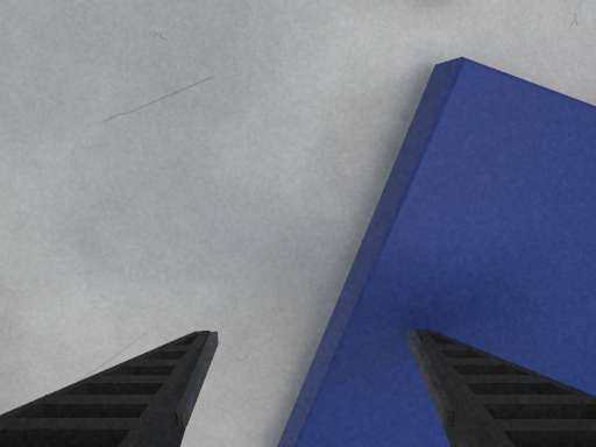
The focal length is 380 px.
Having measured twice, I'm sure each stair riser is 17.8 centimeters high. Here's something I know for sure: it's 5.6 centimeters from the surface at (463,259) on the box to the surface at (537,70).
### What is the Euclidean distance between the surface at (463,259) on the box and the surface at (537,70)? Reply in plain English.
It comes to 5.6 centimeters.

